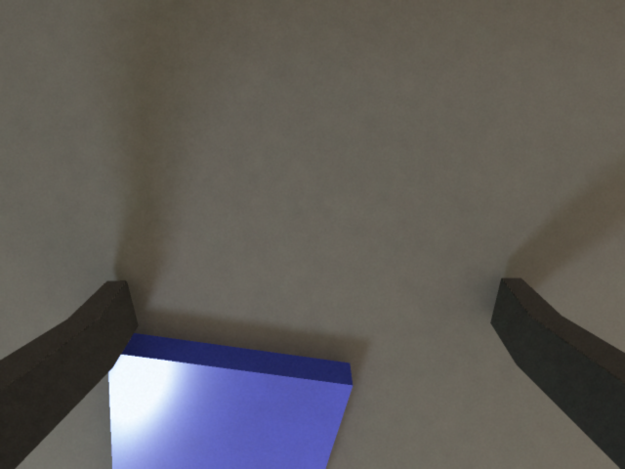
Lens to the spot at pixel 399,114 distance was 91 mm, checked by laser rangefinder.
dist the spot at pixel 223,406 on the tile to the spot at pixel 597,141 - 121 mm
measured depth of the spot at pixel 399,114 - 91 mm
